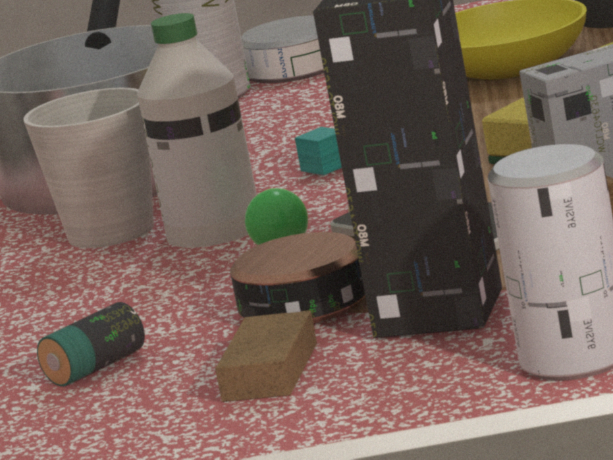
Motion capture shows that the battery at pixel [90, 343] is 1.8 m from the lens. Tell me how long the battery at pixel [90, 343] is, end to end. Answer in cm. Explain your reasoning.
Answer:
Distance = 180.0 cm, as given
Endpoints: (41, 367), (140, 320)
Span in the image = sqrt((140 - 41)**2 + (367 - 320)**2) = 110 px
Focal length ~ 2960 px
Actual span = distance * span in the image / focal length = 180.0 * 110 / 2960 = 6.7 cm
